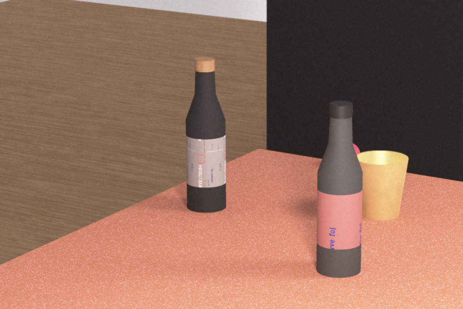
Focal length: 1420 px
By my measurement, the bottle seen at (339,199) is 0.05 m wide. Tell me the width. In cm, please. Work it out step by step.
Actual span = 5.0 cm (as stated)
Answer: 5.0 cm
